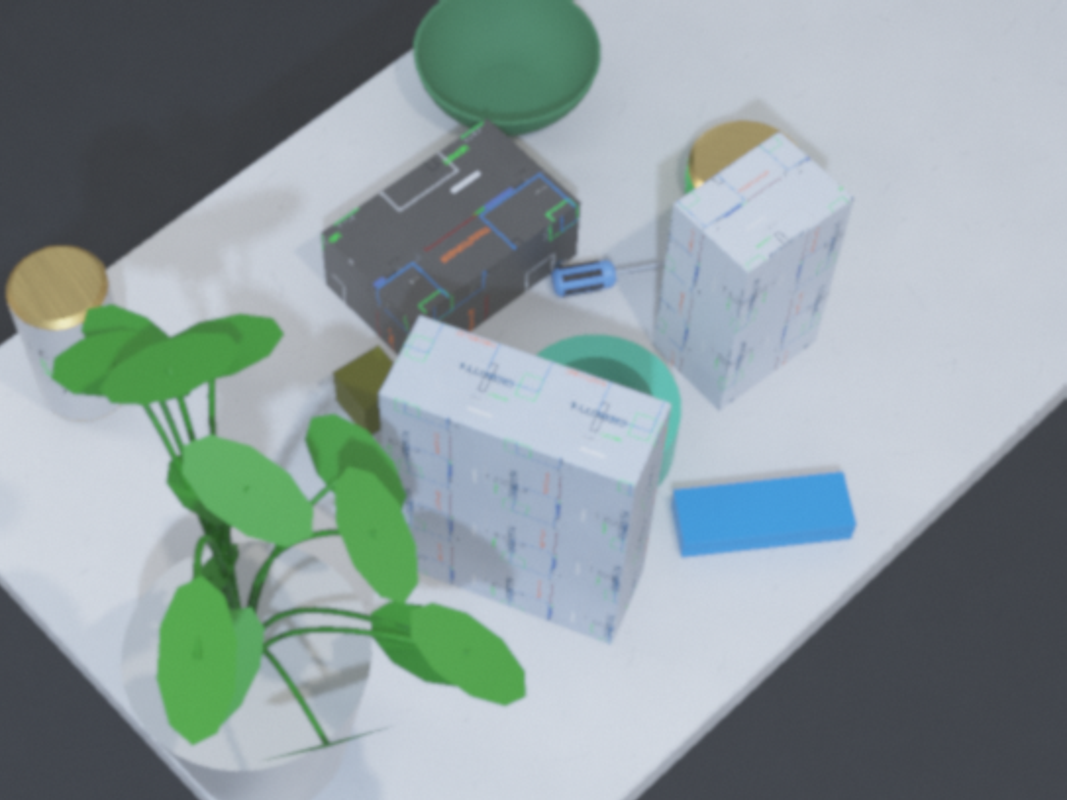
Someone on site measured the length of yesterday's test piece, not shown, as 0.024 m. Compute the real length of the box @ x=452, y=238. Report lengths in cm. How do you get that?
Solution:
Distance from the camera: about 141.1 cm
Edge pixels: (353, 310), (551, 175)
Span in pixels = sqrt((551 - 353)^2 + (310 - 175)^2) = 240 px
Focal length: about 2010 px
Physical span = distance from the camera * span in pixels / focal length = 141.1 * 240 / 2010 = 16.8 cm
